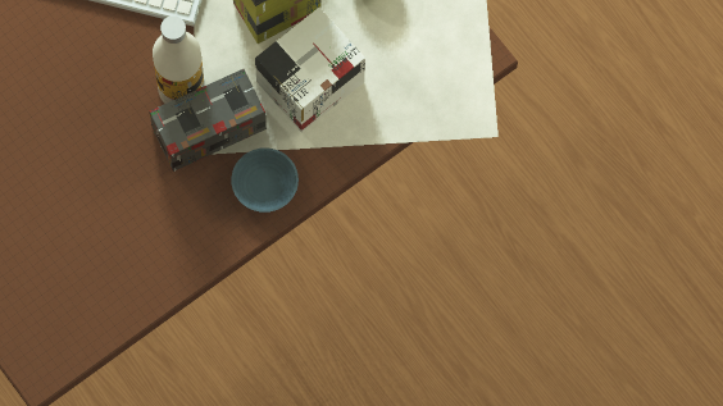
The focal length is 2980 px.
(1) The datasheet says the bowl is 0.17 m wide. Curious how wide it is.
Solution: 0.17 m.
